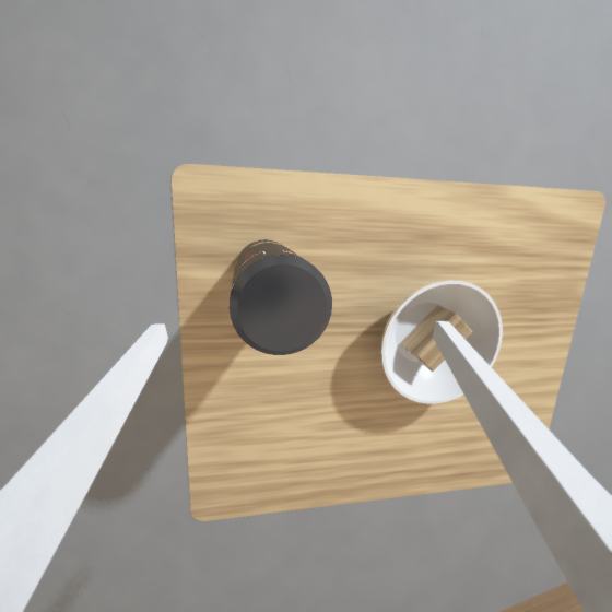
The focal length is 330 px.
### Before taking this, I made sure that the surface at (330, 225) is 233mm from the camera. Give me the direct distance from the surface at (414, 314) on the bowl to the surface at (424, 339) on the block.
24mm

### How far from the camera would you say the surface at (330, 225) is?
233mm

